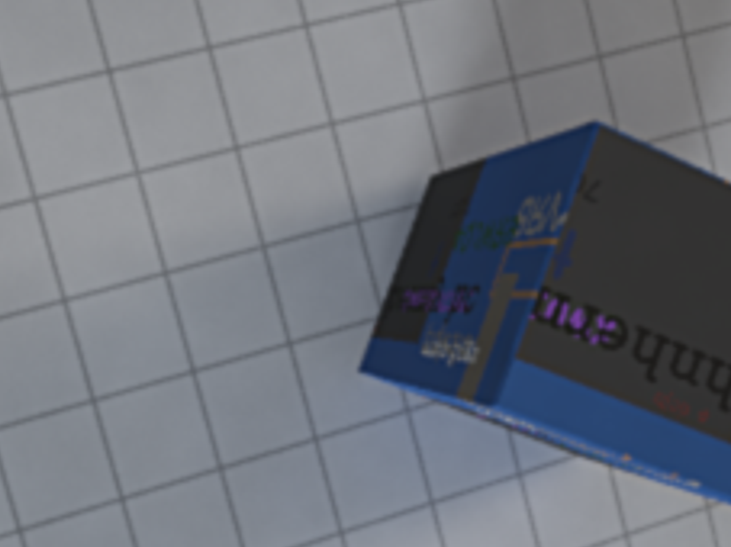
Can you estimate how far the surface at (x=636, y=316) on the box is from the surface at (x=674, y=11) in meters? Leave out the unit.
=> 0.149
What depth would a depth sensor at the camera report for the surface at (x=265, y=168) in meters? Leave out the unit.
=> 0.293
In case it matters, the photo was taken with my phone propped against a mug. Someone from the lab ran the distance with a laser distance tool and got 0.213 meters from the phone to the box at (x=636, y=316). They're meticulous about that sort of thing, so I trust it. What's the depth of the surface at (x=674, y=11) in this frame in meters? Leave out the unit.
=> 0.329
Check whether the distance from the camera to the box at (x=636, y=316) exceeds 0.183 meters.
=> yes
